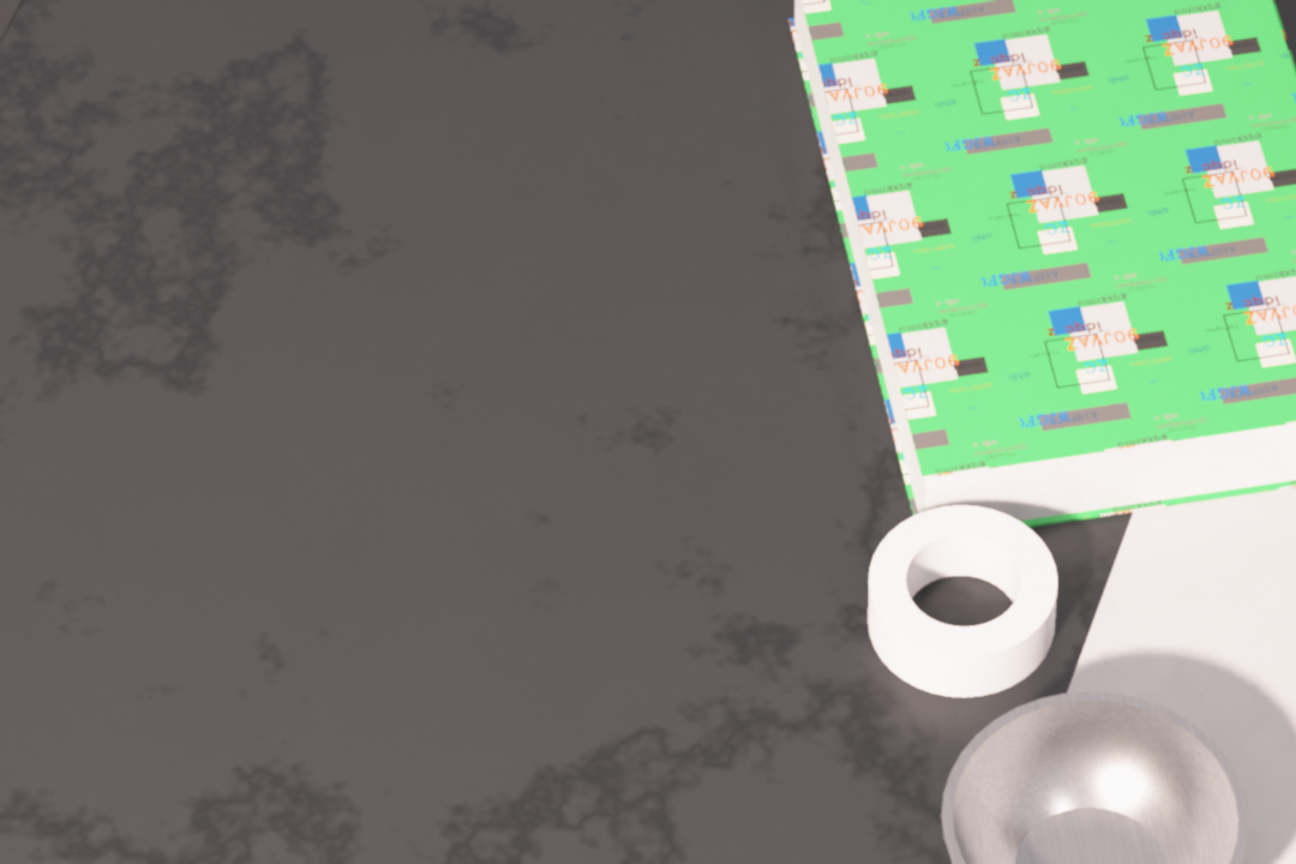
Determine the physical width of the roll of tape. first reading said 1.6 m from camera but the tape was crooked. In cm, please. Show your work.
Depth ≈ 161.2 cm
Endpoints: (869, 601), (1055, 601)
Span in the image = 1055 - 869 = 186 px
Focal length ≈ 5820 px
Physical span = depth × span in the image / focal length = 161.2 × 186 / 5820 = 5.2 cm
